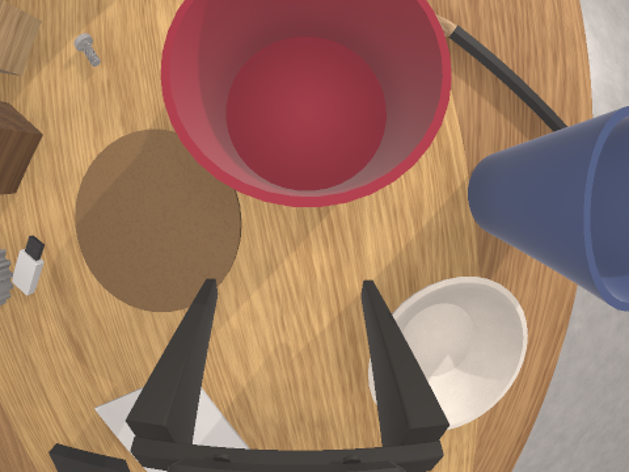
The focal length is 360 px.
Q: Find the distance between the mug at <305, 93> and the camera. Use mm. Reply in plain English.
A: About 171 mm.
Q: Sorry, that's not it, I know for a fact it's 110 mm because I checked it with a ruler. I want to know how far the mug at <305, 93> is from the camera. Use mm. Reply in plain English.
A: The camera is 110 mm from the mug at <305, 93>.
